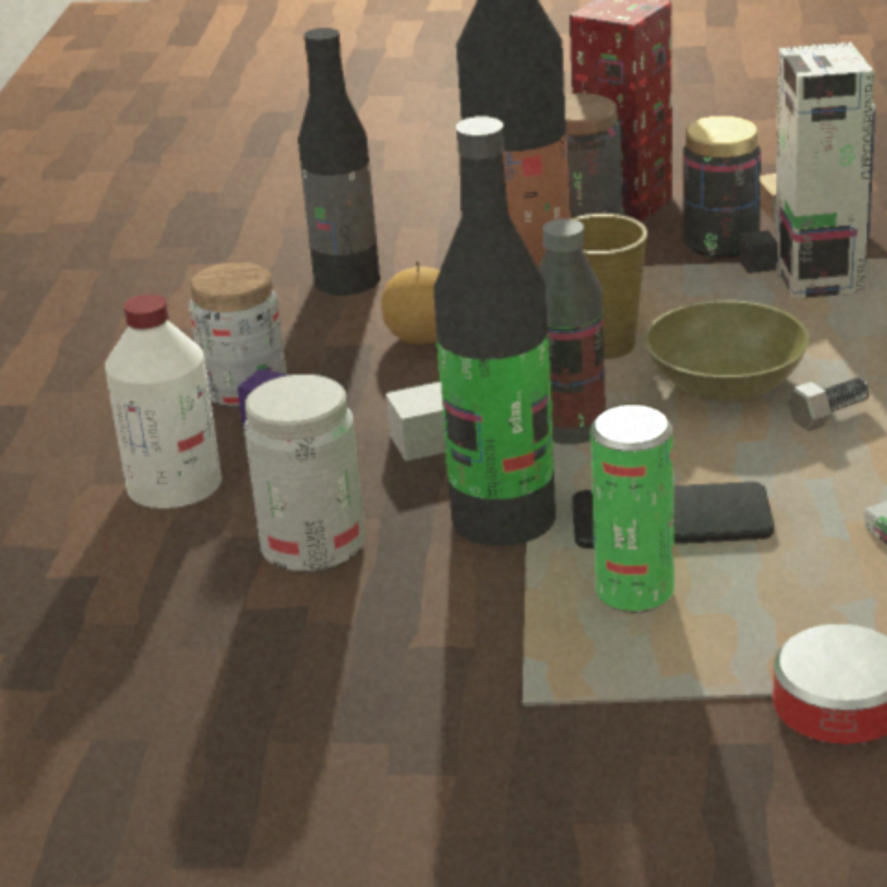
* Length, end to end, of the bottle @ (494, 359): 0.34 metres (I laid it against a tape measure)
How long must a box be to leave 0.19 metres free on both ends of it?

0.72 metres

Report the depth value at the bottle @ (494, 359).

1.45 metres

